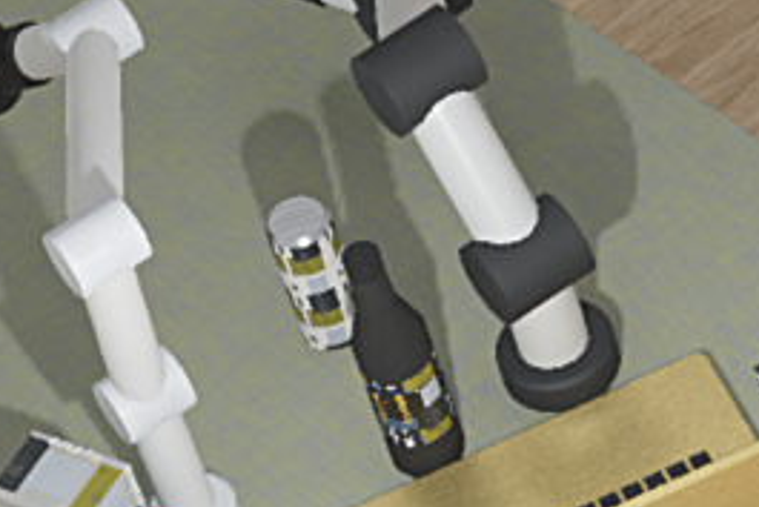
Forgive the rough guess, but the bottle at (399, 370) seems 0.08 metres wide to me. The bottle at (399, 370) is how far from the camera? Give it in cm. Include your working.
Real span ≈ 5.9 cm
Endpoints: (359, 370), (431, 344)
Span in the image = √((431 - 359)² + (370 - 344)²) = 77 px
Focal length ≈ 5740 px
Distance = focal length × real span / span in the image = 5740 × 5.9 / 77 = 439.8 cm
